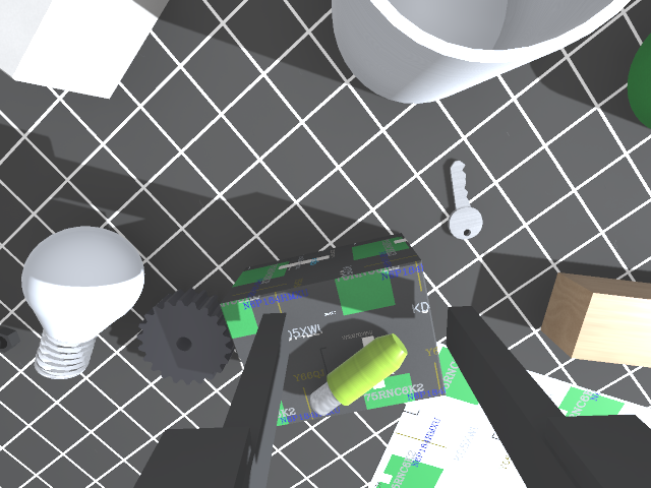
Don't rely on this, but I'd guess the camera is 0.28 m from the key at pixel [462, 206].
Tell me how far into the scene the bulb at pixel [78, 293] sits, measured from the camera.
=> 0.168 m
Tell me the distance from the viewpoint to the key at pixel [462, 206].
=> 0.201 m
